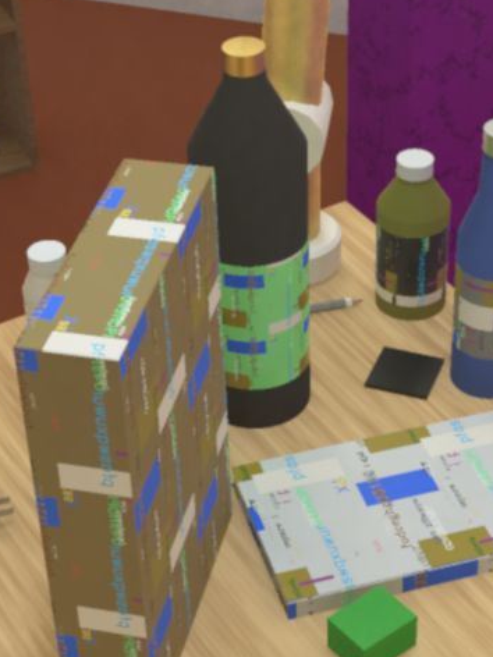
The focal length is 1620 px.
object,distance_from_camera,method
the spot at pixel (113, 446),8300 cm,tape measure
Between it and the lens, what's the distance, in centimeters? It looks closer to 90.3 cm, so I'd double-check that 8300 cm.
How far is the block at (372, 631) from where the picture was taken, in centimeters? 106.6 cm
